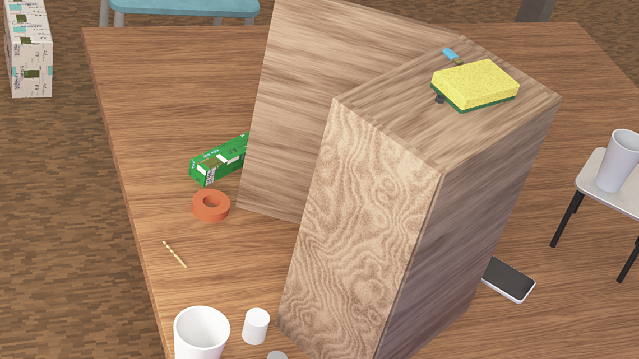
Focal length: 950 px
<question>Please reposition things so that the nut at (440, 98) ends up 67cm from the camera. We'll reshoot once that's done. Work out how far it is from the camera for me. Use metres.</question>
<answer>roughly 1.29 m</answer>
